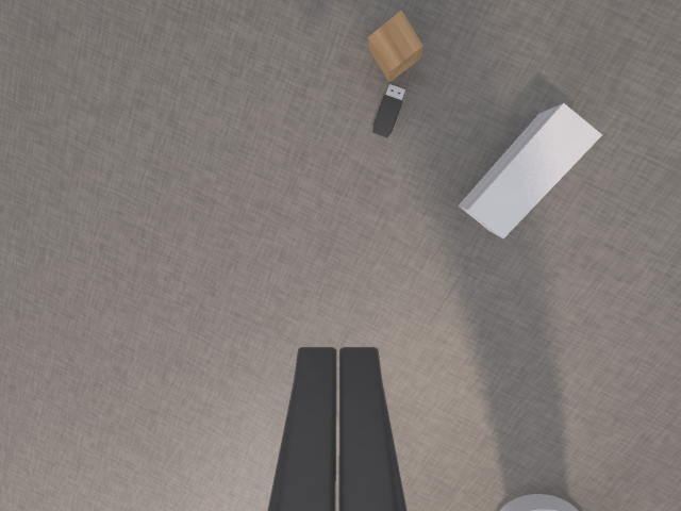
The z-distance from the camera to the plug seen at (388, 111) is 29.1 cm.
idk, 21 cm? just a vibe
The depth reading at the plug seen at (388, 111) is 29.1 cm.
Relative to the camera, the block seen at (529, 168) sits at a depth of 25.4 cm.
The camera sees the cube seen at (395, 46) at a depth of 26.1 cm.
